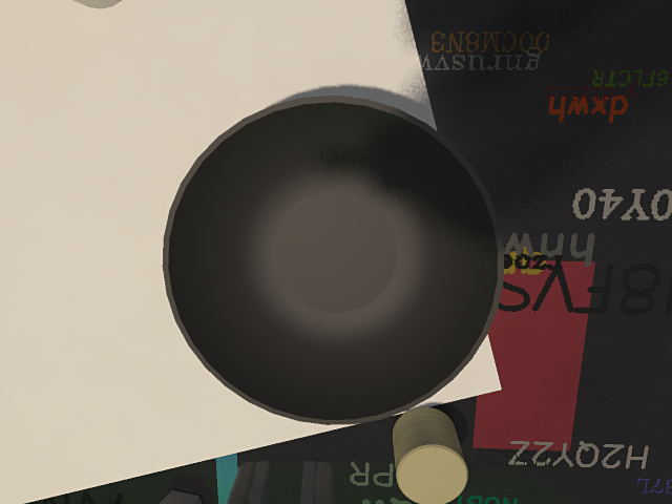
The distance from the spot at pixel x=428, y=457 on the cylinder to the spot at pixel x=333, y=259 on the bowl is 12cm.
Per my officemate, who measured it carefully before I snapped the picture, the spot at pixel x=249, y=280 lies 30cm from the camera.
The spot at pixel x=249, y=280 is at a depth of 30cm.
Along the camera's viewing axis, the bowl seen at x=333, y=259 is 30cm out.
